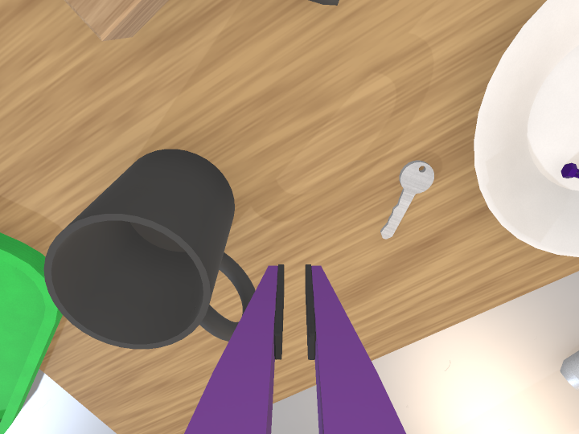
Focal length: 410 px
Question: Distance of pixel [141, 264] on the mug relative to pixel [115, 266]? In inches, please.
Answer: 0.7

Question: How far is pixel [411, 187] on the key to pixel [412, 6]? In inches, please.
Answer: 3.8

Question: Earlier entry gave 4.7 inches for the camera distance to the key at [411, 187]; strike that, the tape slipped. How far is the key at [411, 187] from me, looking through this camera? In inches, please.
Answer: 9.6

